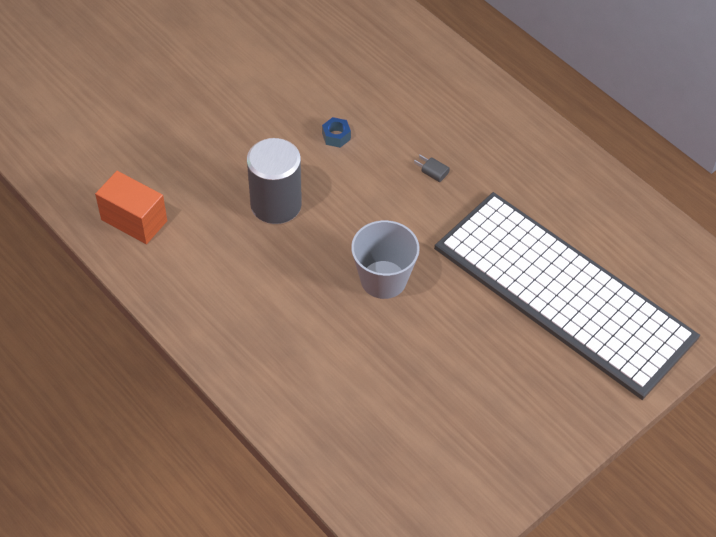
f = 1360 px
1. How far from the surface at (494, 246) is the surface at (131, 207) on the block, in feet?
Approximately 1.7 feet.
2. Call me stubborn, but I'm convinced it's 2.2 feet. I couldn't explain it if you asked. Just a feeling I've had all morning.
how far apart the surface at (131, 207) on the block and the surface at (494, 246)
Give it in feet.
Roughly 1.7 feet in a straight line.
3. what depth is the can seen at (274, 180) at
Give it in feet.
About 6.1 feet.
